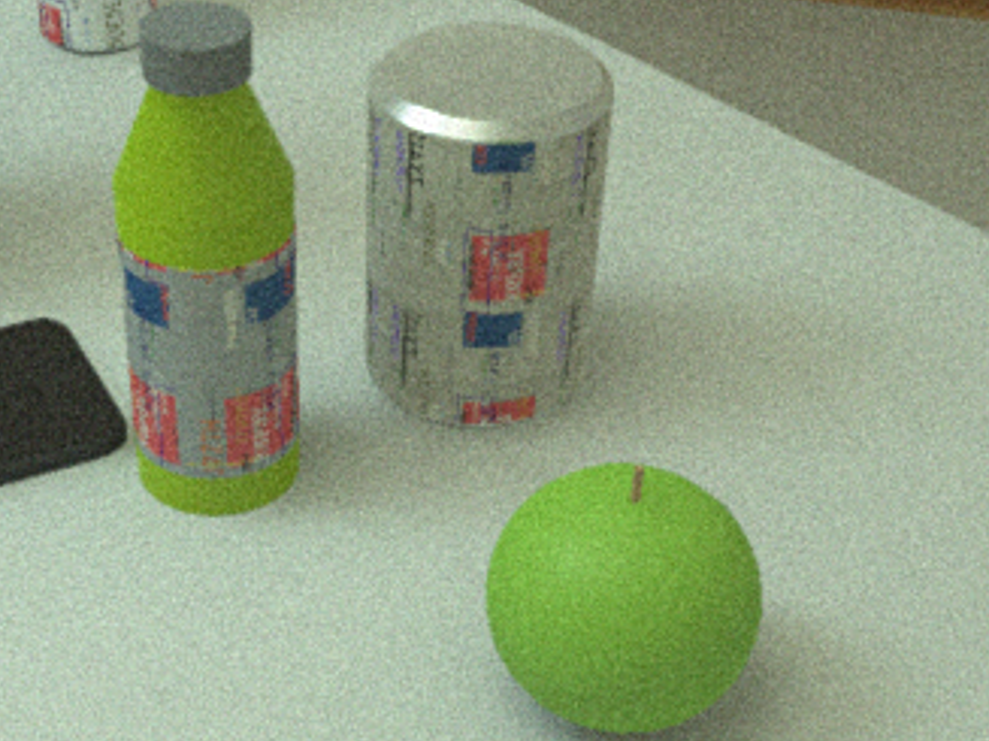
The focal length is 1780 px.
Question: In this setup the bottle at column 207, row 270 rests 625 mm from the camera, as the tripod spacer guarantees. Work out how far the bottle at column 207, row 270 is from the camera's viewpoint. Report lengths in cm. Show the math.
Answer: Distance ~ 62.5 cm (given)
So the depth is 62.5 cm.
